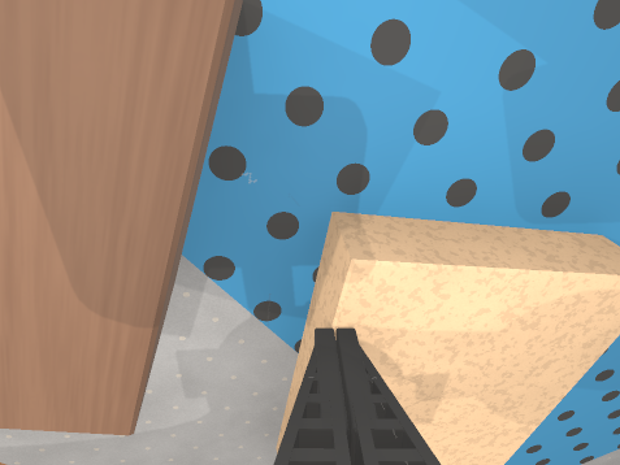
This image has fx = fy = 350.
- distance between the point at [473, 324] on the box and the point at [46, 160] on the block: 4.4 inches
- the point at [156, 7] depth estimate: 1.4 inches
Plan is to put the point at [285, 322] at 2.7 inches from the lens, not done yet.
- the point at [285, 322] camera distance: 5.3 inches
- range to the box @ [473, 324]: 4.3 inches
